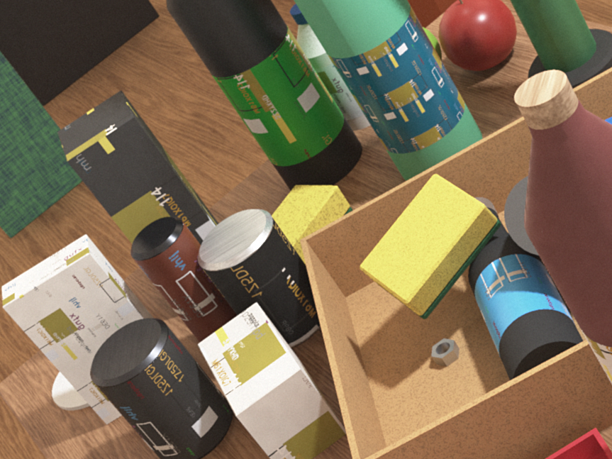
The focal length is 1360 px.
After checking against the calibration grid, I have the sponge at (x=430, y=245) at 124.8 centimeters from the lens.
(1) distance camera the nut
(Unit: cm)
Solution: Approx. 127.2cm.
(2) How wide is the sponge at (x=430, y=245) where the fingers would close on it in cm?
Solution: Approx. 8.1cm.
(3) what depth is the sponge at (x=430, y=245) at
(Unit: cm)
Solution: 124.8cm.
